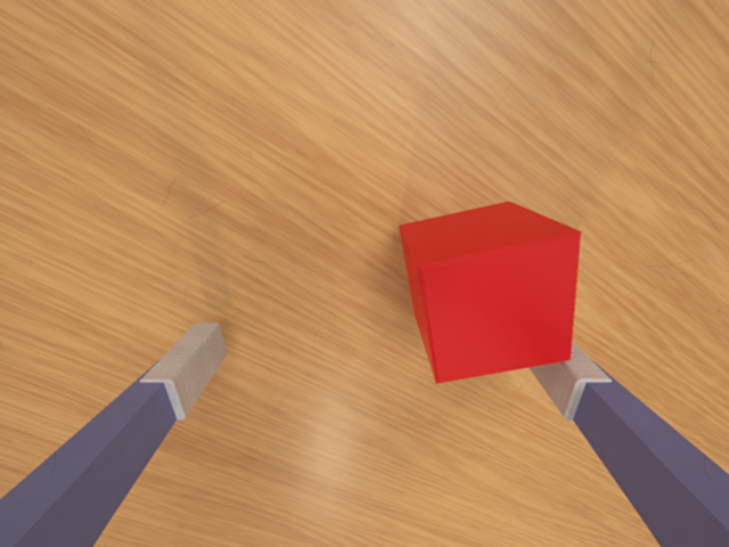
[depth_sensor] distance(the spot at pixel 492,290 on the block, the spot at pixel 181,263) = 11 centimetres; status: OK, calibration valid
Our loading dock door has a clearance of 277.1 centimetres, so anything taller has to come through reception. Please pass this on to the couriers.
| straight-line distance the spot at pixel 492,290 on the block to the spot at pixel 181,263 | 11 centimetres |
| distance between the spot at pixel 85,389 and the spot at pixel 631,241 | 24.2 centimetres |
